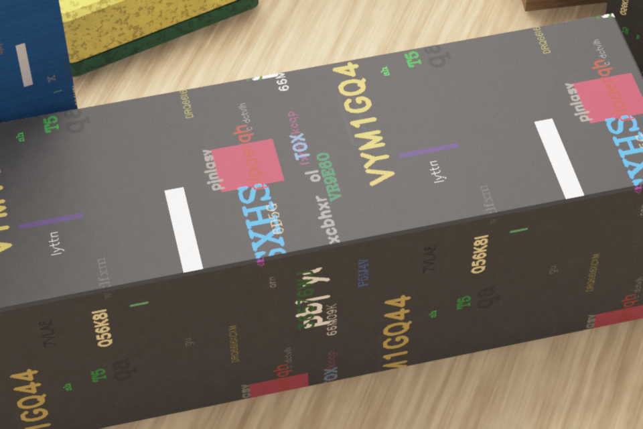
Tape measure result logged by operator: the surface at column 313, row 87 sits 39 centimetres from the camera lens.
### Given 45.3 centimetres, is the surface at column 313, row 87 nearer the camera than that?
Yes

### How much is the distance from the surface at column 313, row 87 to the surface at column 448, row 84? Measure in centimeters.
I get 2.9 centimetres.

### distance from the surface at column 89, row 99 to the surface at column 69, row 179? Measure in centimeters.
Straight line: 8.5 centimetres.

